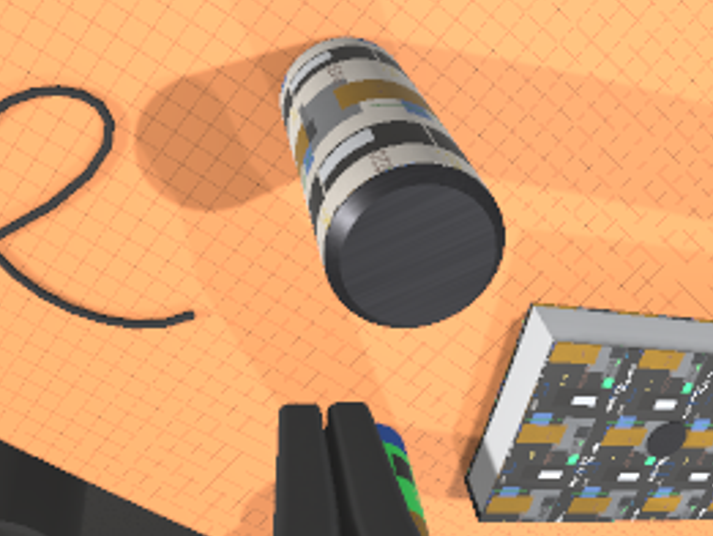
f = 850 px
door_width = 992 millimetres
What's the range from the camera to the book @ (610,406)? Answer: 422 millimetres
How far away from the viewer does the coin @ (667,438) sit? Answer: 440 millimetres
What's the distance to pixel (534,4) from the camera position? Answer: 344 millimetres
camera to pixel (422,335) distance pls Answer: 421 millimetres
